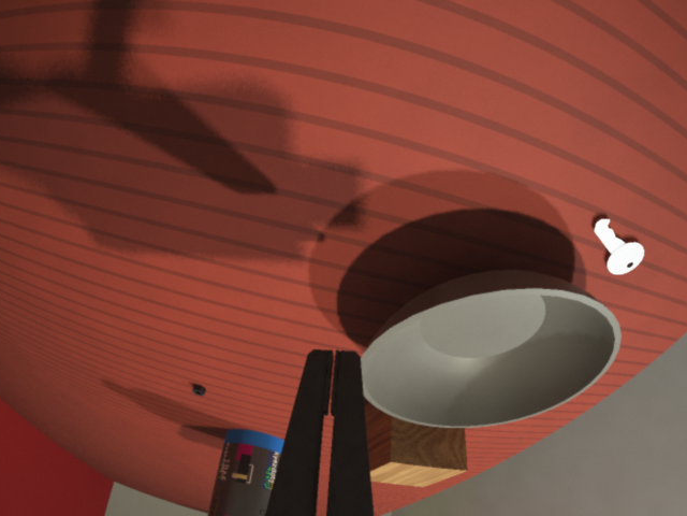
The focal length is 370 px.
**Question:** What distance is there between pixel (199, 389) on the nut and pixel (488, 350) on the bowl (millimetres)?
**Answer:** about 209 mm

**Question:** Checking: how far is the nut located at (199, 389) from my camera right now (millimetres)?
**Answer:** about 258 mm

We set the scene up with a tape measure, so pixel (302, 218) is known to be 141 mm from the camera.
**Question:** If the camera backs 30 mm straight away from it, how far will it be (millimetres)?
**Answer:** 171 mm

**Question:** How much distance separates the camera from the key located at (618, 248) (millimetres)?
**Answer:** about 127 mm

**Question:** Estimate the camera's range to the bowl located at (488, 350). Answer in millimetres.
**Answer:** about 183 mm

